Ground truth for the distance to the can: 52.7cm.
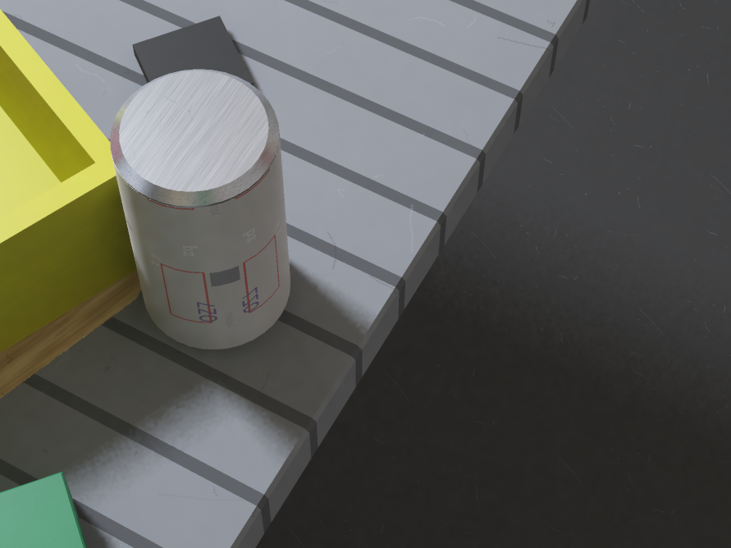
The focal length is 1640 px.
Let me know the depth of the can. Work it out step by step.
Distance from the camera ≈ 52.7 cm (as stated)
There's nothing to calculate: the depth is 52.7 cm.
